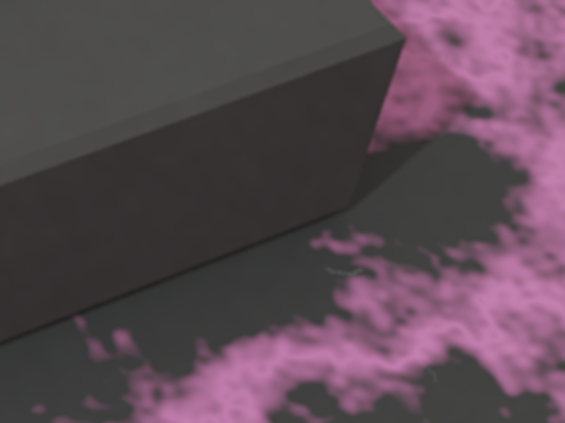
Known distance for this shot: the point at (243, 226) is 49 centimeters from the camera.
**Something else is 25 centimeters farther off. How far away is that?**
That comes to 74 centimeters.

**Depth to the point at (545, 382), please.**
The depth is 49.1 centimeters.

